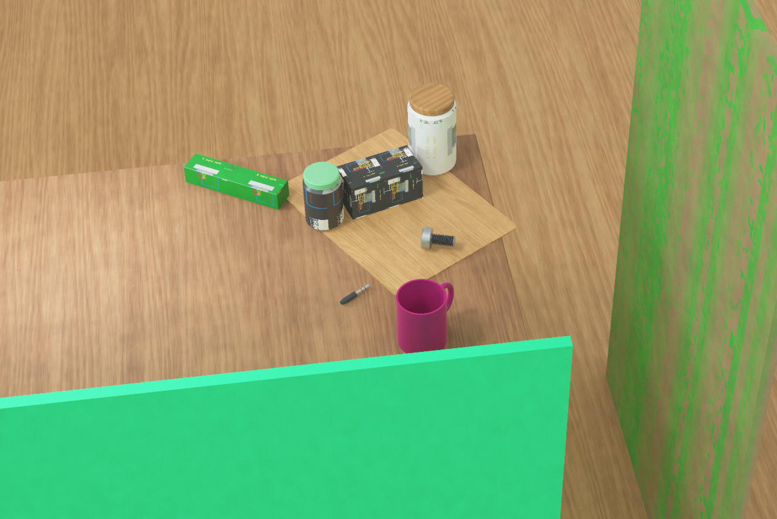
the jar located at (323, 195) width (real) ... 0.07 m
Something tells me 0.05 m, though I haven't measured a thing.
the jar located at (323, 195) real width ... 0.07 m
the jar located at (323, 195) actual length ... 0.12 m
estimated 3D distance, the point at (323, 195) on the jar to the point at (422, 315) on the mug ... 0.34 m
